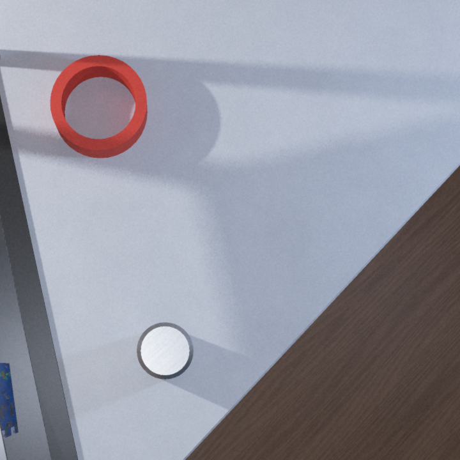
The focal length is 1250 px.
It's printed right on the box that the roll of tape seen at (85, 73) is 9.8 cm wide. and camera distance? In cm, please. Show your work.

Physical size = 9.8 cm, as given
Edge pixels: (52, 118), (146, 94)
Size in pixels = √((146 - 52)² + (118 - 94)²) = 97 px
Depth = focal length × physical size / size in pixels = 1250 × 9.8 / 97 = 126.3 cm
